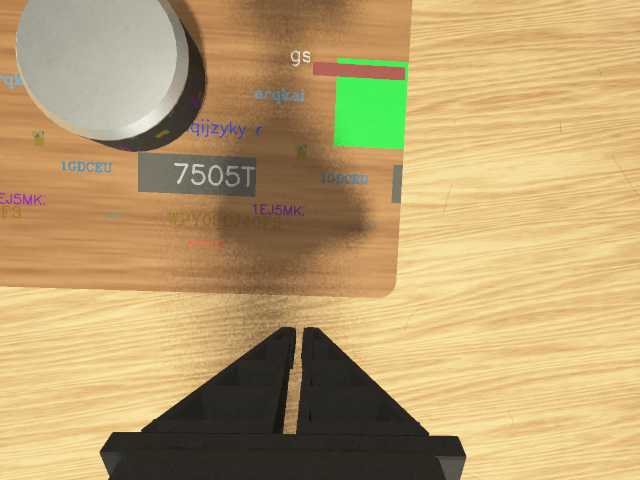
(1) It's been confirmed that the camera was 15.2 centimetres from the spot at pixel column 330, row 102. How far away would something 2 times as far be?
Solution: 30.4 centimetres
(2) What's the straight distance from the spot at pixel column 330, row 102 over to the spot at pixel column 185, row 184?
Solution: 8.4 centimetres
